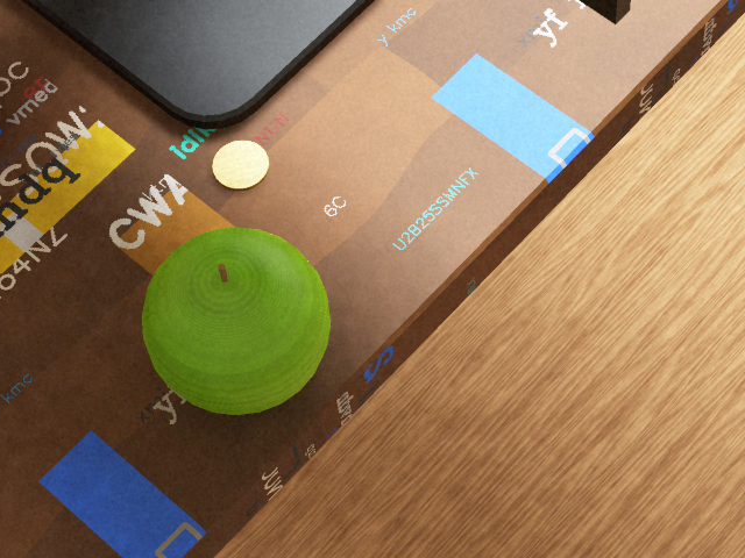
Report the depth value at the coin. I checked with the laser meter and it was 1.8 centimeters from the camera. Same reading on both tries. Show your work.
1.8 centimeters can't be right, so I'll go by the picture.
True size ~ 2.4 cm
Opposite edges: (212, 165), (268, 165)
Apparent size = 268 - 212 = 56 px
Focal length ~ 2010 px
Depth = focal length * true size / apparent size = 2010 * 2.4 / 56 = 86.1 cm
